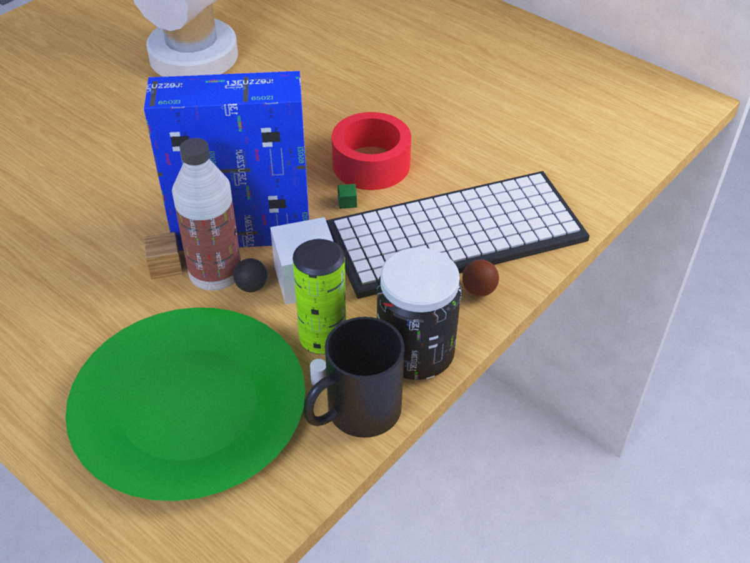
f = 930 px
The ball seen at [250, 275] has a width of 3.9 centimeters.
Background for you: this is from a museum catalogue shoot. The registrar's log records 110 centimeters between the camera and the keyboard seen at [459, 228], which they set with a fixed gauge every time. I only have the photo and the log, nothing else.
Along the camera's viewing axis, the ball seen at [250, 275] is 102.2 centimeters out.
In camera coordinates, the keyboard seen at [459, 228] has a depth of 110 centimeters.
